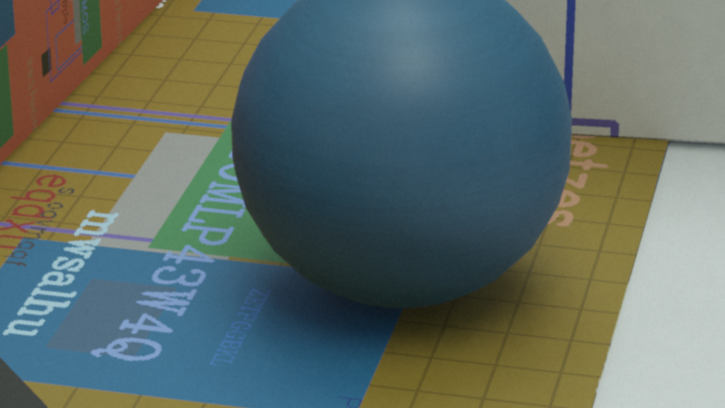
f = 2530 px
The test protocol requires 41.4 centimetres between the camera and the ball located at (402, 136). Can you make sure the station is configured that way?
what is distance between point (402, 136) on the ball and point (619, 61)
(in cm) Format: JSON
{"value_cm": 11.4}
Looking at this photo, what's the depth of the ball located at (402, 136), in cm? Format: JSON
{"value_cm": 46.3}
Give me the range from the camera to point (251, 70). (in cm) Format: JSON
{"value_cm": 48.5}
